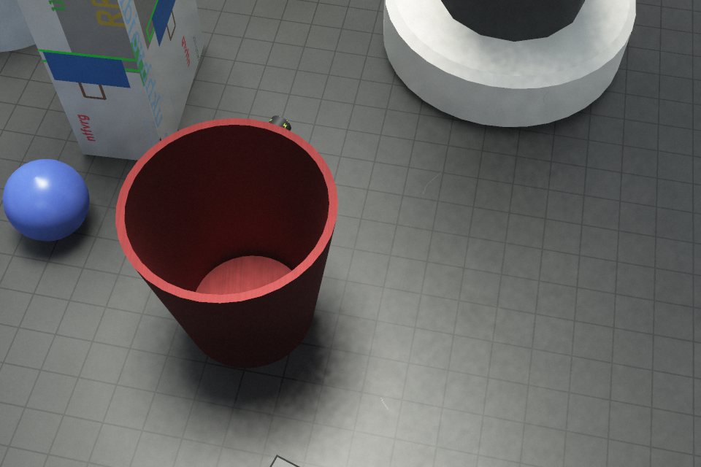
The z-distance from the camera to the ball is 14.3 in.
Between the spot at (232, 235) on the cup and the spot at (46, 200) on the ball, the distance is 3 in.
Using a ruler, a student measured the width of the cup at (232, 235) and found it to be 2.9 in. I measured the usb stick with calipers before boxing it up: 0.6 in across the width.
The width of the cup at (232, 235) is 2.9 in.
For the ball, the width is 1.3 in.
